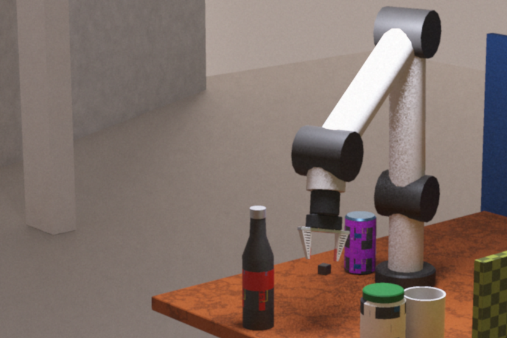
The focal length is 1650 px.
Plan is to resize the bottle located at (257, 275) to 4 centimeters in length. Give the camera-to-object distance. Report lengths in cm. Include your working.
True size ≈ 23.7 cm
Opposite edges: (258, 206), (258, 330)
Size in pixels = 330 - 206 = 124 px
Depth = focal length · true size / size in pixels = 1650 · 23.7 / 124 = 315.4 cm
